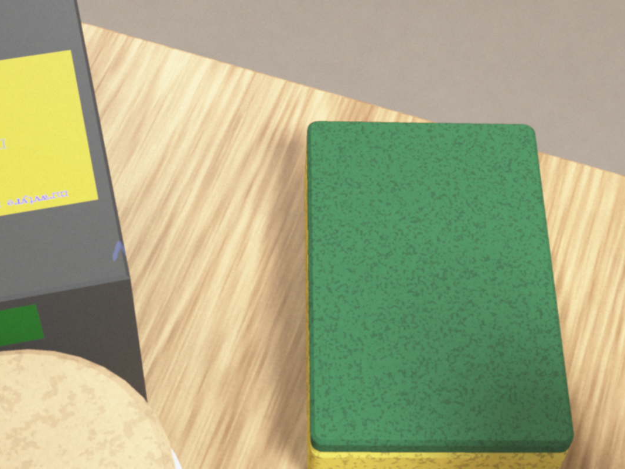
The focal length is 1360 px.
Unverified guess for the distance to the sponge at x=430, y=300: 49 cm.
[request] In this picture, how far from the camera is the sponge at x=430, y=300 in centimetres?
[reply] The camera is 35 cm from the sponge at x=430, y=300.
